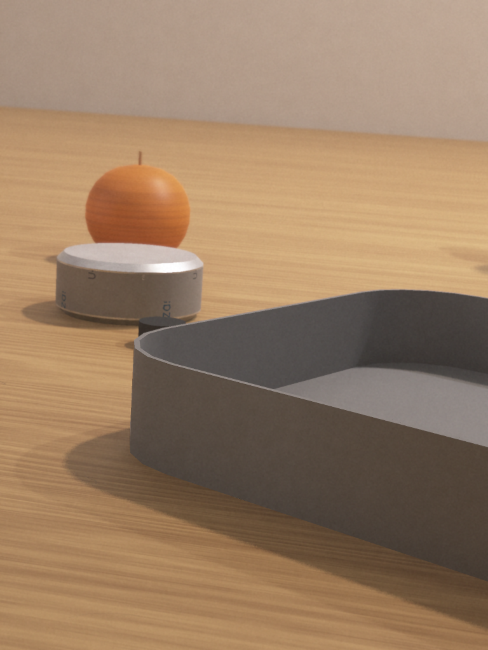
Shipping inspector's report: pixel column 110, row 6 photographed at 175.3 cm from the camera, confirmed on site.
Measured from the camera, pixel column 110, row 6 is 175.3 cm away.
